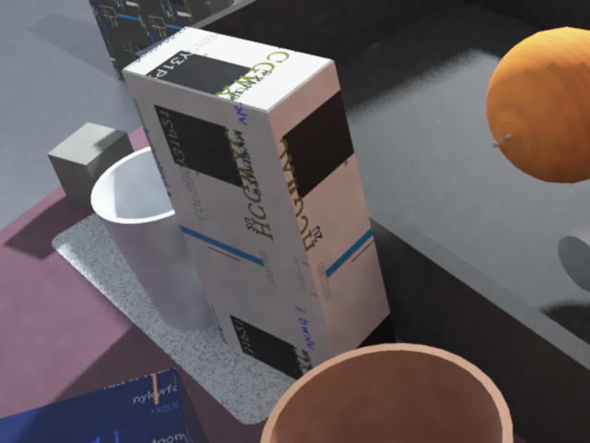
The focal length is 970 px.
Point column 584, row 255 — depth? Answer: 16.9 in
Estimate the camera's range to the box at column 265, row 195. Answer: 15.1 in
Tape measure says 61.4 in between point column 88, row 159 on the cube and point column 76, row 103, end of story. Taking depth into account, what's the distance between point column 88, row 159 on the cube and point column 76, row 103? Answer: 61.4 in
